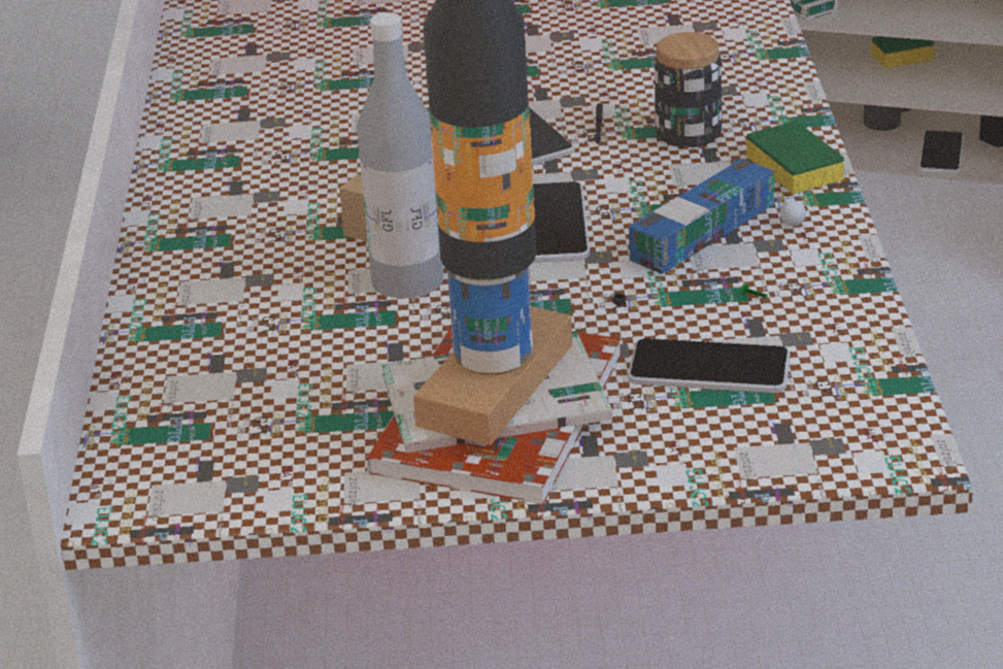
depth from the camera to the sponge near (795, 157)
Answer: Around 8.2 ft.
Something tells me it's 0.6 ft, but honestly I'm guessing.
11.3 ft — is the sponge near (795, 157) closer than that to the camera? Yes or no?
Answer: Yes
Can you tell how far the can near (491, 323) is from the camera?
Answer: Estimated at 6.8 ft.
